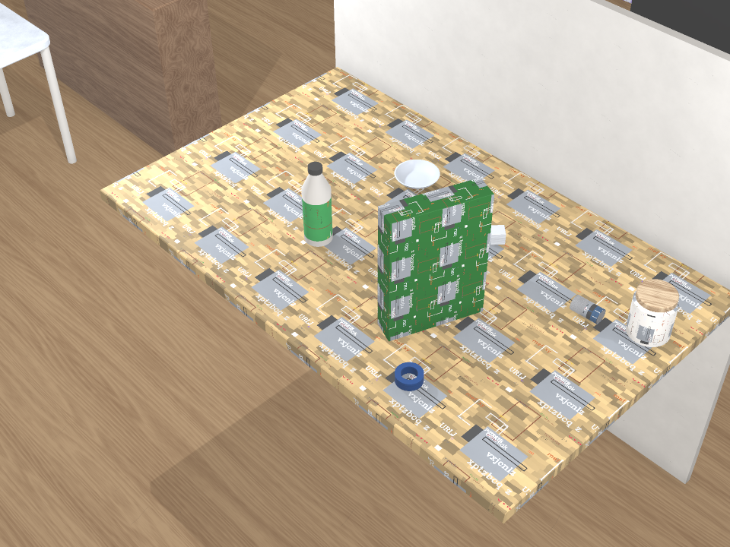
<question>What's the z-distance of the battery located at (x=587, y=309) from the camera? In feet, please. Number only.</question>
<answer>6.6</answer>
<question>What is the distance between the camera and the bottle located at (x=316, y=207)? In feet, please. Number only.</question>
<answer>7</answer>
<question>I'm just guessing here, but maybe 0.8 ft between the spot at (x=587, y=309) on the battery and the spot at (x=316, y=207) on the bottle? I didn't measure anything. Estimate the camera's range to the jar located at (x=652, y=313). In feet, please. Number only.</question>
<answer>6.3</answer>
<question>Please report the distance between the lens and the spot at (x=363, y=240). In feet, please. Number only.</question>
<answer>7.3</answer>
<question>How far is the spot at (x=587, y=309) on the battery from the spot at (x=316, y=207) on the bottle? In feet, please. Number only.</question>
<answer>1.9</answer>
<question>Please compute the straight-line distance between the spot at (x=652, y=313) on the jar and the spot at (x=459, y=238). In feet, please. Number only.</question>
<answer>1.3</answer>
